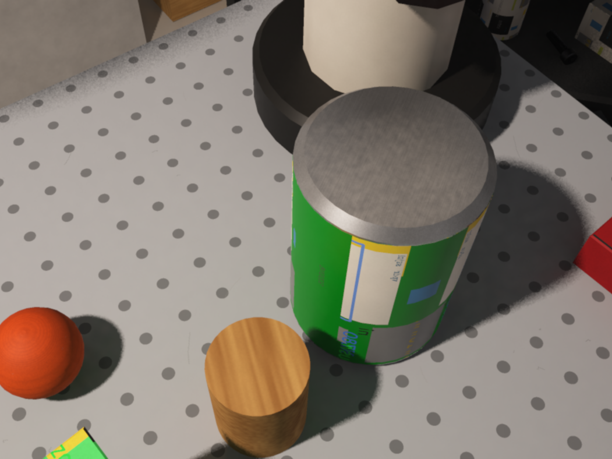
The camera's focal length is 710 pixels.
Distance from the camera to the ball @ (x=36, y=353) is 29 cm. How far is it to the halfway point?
14.5 cm
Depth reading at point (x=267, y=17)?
41.5 cm
